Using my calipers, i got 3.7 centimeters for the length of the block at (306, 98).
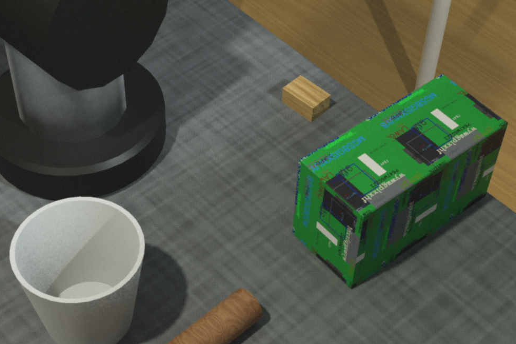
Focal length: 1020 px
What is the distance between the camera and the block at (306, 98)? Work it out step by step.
True span = 3.7 cm, as given
Edges: (286, 85), (325, 111)
Span in the image = sqrt((325 - 286)**2 + (111 - 85)**2) = 47 px
Depth = focal length * true span / span in the image = 1020 * 3.7 / 47 = 80.3 cm
